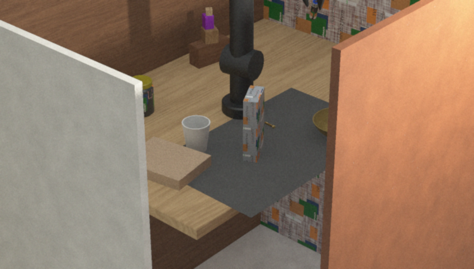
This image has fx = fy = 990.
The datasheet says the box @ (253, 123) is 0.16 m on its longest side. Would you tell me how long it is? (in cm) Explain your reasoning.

True span ≈ 16.0 cm (given)
So the length is 16.0 cm.
